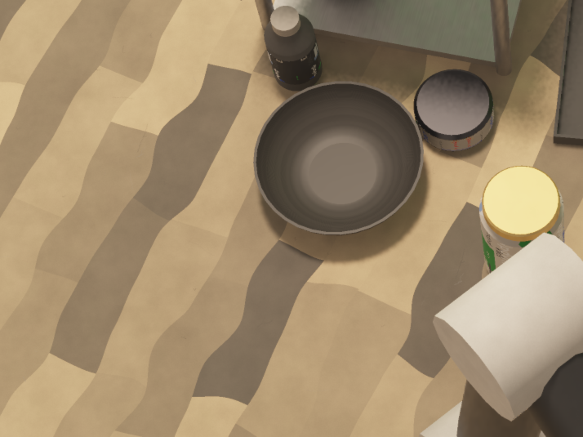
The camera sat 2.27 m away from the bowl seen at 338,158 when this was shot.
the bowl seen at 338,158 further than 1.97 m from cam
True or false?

true

